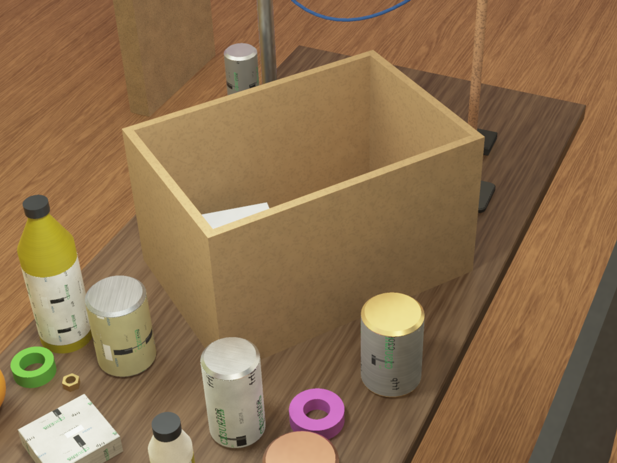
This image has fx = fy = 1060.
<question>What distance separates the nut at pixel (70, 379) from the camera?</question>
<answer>130.7 centimetres</answer>
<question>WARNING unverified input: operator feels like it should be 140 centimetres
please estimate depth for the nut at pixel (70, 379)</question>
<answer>130.7 centimetres</answer>
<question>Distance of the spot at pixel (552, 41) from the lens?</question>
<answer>364 centimetres</answer>
